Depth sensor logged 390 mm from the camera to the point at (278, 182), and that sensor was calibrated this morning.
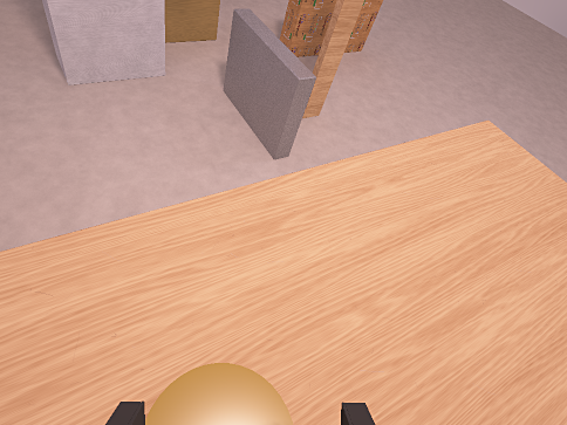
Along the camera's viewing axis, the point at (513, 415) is 292 mm out.
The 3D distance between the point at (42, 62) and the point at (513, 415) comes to 1920 mm.
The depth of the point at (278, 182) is 390 mm.
